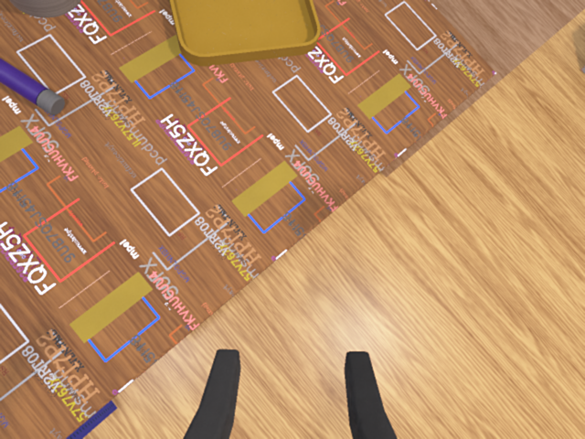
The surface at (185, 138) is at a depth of 356 mm.
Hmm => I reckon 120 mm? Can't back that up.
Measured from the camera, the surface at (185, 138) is 356 mm away.
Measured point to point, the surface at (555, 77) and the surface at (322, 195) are 1670 mm apart.
